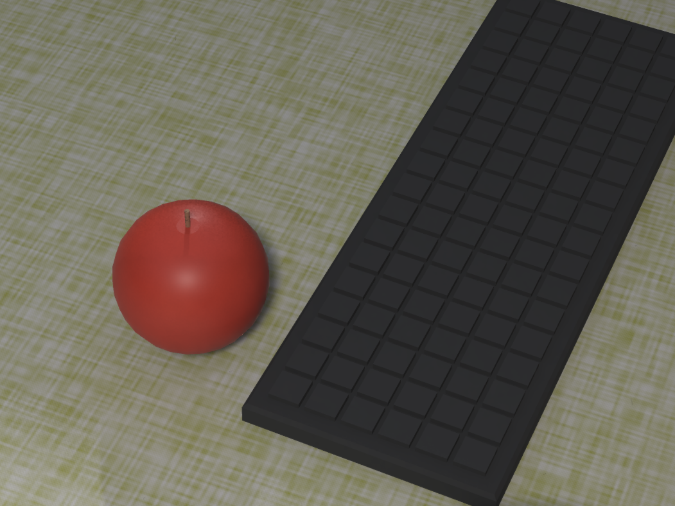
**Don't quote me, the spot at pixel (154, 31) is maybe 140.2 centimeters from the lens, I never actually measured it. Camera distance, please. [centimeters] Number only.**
106.4

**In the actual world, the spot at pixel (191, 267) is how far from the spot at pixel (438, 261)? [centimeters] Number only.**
14

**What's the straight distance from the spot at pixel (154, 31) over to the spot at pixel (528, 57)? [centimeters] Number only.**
22.3

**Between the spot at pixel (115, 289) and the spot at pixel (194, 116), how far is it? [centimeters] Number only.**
17.6

